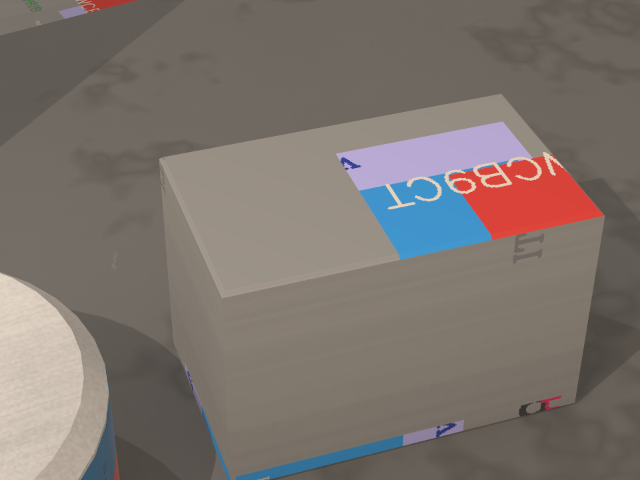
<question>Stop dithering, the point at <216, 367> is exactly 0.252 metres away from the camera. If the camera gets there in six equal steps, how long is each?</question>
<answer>0.042 metres.</answer>
